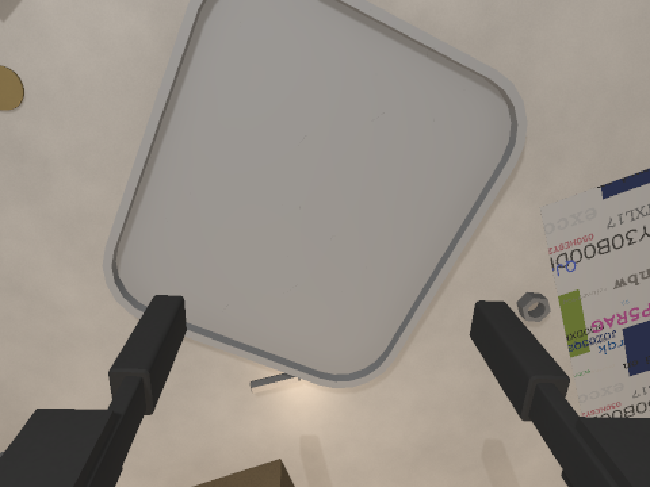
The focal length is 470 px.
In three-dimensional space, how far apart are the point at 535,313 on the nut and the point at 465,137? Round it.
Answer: 12 cm
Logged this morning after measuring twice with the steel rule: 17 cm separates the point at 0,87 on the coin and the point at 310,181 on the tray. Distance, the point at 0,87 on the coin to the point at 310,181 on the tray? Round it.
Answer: 17 cm
